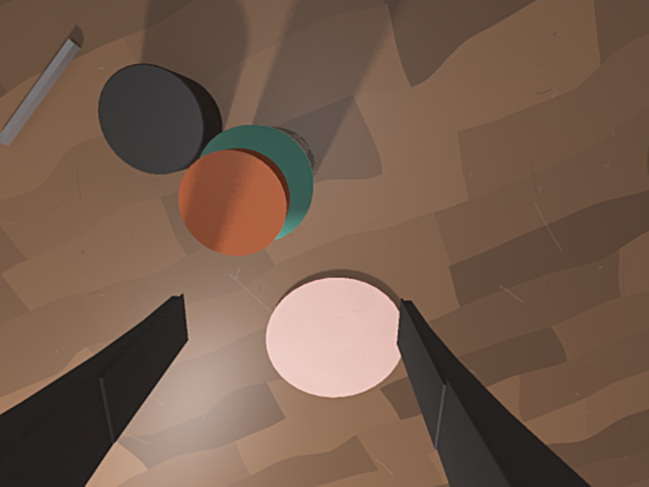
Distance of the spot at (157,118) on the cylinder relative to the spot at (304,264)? Roughly 11.5 cm
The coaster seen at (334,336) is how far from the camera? Roughly 23.1 cm
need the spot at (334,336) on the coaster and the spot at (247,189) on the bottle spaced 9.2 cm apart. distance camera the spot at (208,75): Roughly 18.2 cm
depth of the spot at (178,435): Roughly 26.2 cm
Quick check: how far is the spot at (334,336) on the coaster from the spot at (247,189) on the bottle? Roughly 16.2 cm
